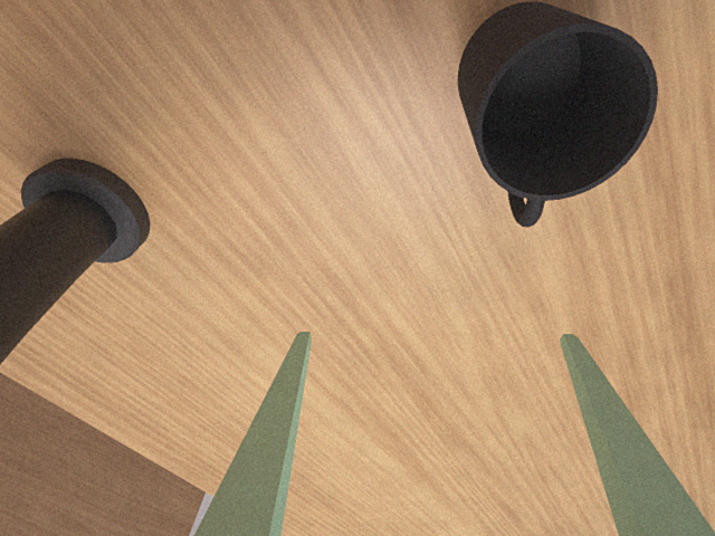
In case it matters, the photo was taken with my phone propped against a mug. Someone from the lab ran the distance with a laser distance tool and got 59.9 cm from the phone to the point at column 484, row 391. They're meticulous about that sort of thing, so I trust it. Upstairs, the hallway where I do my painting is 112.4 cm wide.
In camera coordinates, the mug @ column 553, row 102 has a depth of 33.8 cm.
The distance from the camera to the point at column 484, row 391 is 59.9 cm.
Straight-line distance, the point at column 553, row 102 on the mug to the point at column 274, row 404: 33.4 cm.
